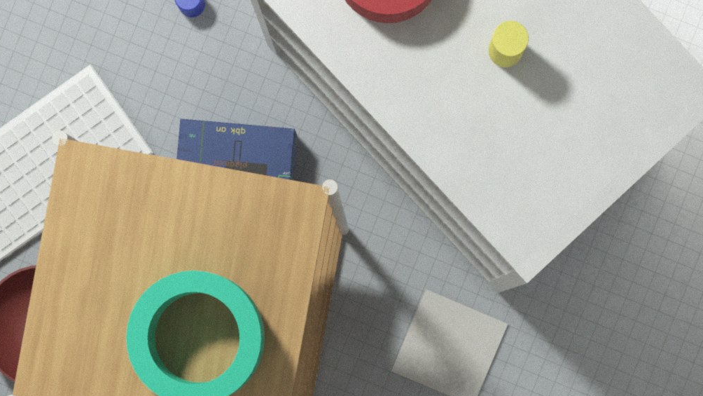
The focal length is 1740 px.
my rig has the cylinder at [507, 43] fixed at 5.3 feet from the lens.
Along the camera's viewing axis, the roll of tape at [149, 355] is 4.7 feet out.
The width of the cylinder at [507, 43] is 0.1 feet.
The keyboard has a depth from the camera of 6.8 feet.
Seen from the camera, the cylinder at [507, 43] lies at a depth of 5.3 feet.
